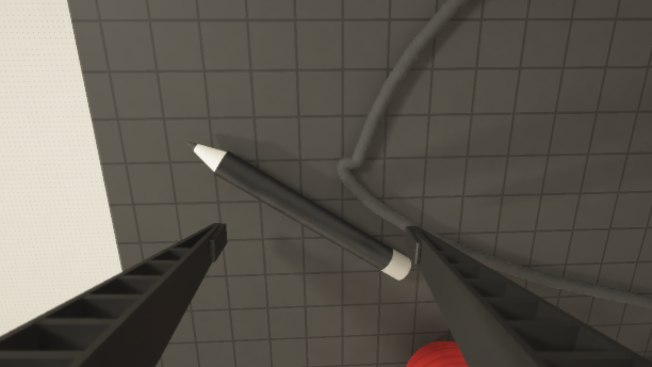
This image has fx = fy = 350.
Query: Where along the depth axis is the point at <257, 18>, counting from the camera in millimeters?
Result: 133
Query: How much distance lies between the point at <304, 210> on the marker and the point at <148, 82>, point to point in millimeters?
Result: 79
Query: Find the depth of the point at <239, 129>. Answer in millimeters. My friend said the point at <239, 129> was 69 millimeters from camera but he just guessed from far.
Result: 144
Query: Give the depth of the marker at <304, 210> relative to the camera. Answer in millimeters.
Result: 144
